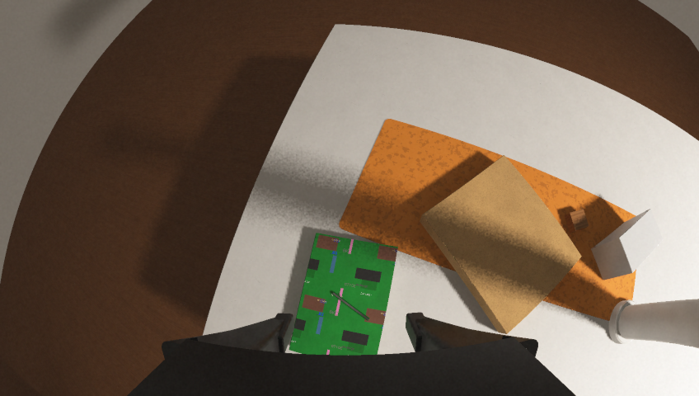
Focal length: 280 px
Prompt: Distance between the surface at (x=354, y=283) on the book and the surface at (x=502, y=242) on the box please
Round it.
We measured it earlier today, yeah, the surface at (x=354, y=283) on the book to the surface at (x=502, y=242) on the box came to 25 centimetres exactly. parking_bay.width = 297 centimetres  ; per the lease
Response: Based on your figure, 25 centimetres.

